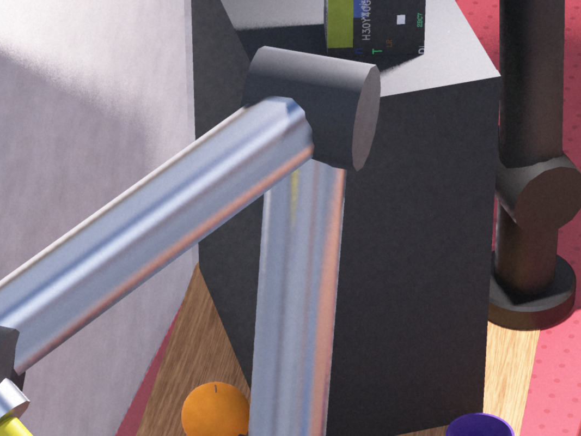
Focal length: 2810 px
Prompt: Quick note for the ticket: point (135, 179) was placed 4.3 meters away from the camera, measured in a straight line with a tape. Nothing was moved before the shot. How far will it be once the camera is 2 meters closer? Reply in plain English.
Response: Going by the figure you gave, it's 2.3 meters.

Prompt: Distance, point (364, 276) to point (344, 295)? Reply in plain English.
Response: I get 0.03 meters.

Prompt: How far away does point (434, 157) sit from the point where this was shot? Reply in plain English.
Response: That's 3.04 meters.

